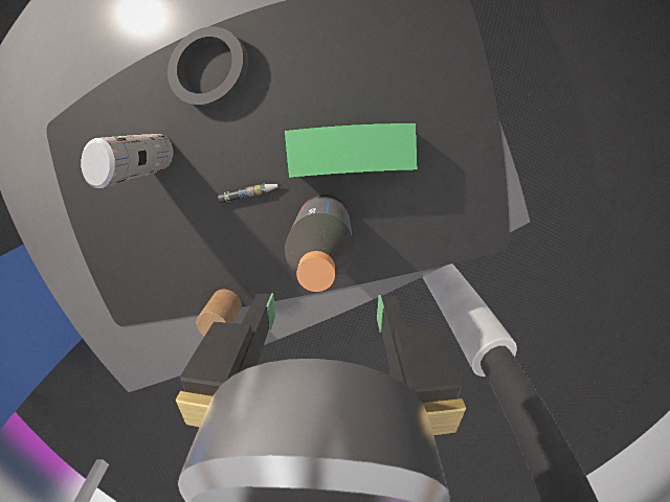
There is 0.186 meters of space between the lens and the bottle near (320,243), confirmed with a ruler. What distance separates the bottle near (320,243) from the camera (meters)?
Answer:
0.186 meters
